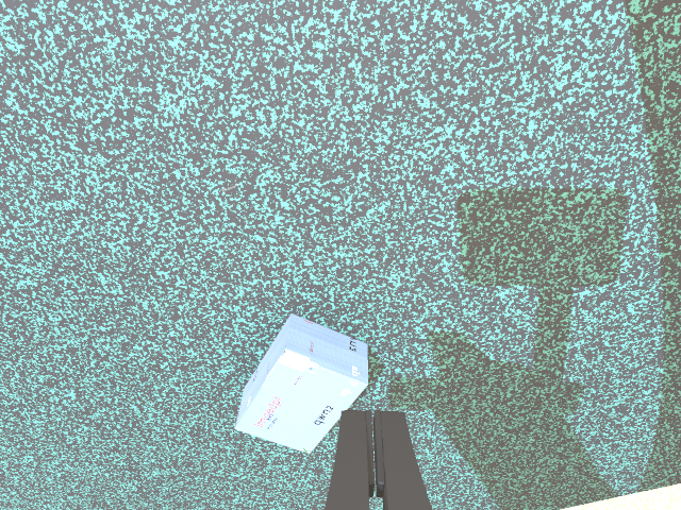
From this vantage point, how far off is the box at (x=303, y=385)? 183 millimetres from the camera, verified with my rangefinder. 183 millimetres.
